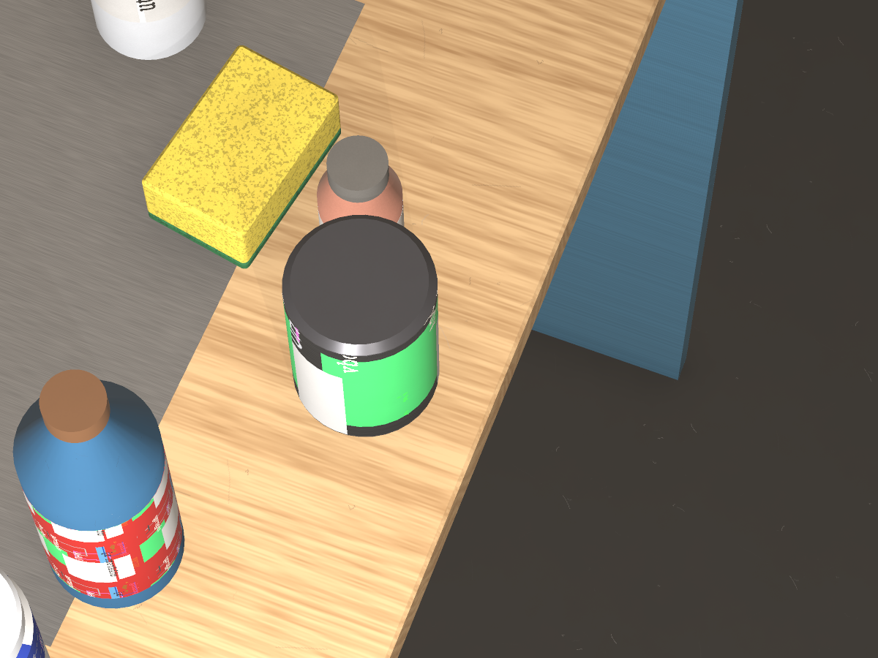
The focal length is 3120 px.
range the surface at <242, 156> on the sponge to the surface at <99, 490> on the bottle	25 centimetres
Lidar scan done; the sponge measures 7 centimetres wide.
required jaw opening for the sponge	7 centimetres
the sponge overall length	10 centimetres
